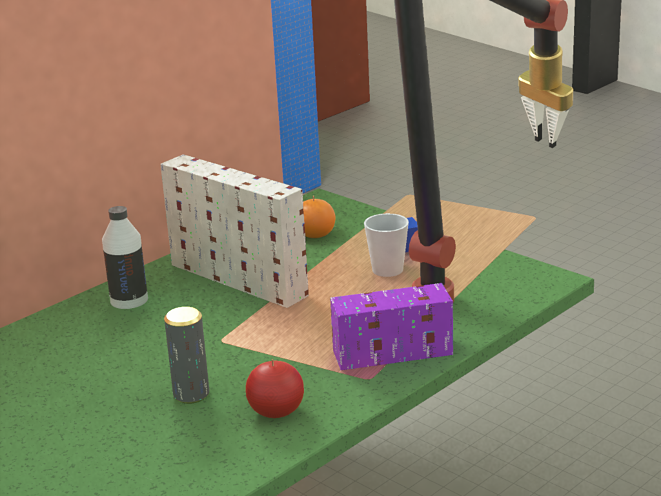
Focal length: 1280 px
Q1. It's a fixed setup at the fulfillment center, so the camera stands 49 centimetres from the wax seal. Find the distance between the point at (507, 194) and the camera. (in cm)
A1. roughly 422 centimetres

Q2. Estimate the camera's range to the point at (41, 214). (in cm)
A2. roughly 223 centimetres

